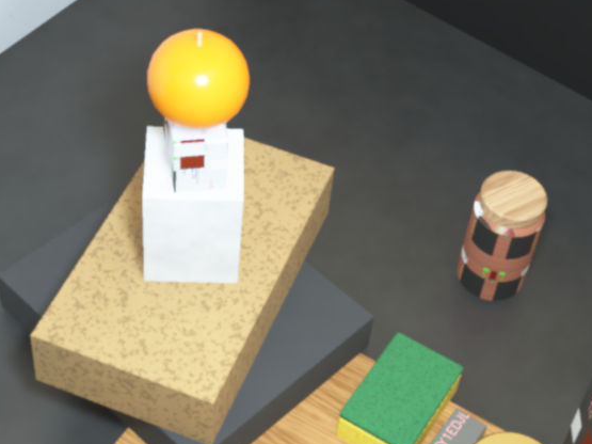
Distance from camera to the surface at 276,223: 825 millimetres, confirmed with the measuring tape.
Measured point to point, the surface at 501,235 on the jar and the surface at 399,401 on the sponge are 128 millimetres apart.
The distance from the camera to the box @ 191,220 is 746 millimetres.
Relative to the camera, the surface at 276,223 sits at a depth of 825 millimetres.
